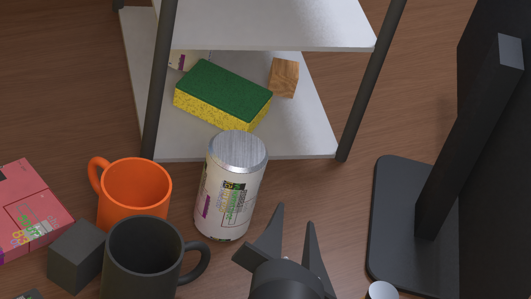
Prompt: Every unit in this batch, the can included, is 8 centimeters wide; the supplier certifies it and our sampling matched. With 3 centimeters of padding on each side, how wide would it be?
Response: 14 centimeters

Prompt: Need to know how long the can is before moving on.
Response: 16.6 centimeters

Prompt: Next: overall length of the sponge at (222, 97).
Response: 14.8 centimeters

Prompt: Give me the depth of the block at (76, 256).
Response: 107.6 centimeters

